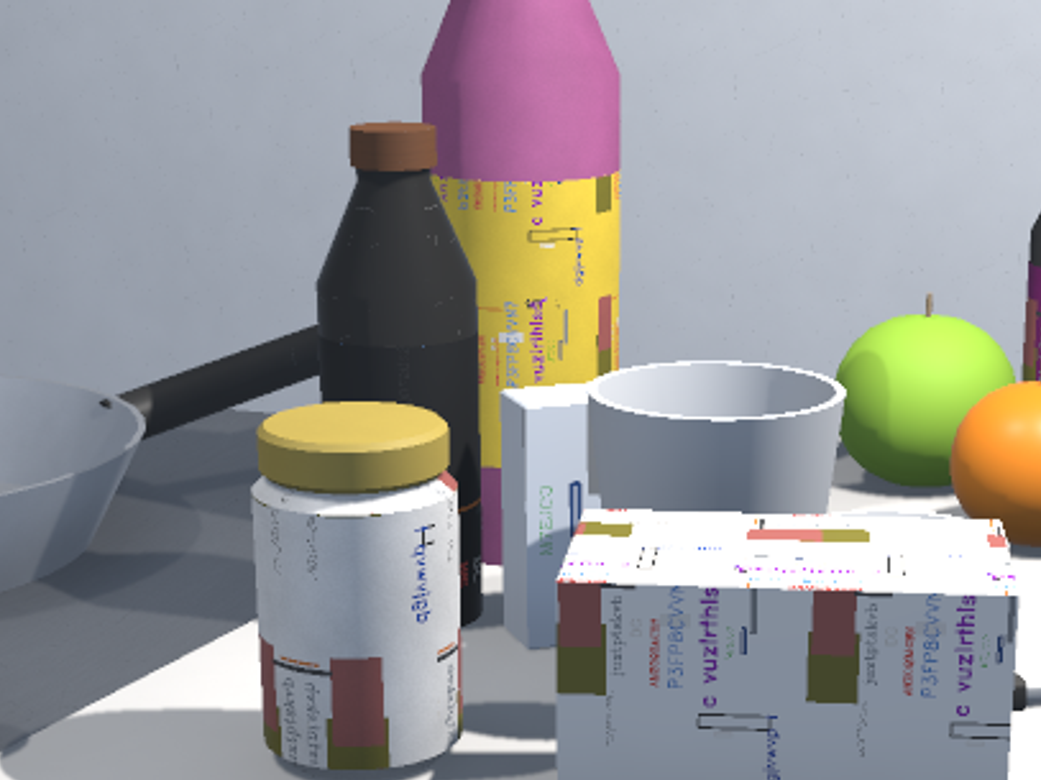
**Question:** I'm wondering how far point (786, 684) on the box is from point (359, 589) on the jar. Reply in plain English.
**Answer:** Between point (359, 589) on the jar and point (786, 684) on the box, the distance is 13.1 cm.

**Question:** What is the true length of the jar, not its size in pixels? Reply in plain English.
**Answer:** The overall length of the jar works out to 11.3 cm.

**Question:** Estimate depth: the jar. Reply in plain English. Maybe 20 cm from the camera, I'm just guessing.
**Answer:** The distance between the lens and the jar is 65.6 cm.

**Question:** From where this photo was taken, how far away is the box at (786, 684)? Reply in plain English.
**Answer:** In camera coordinates, the box at (786, 684) has a depth of 61.7 cm.

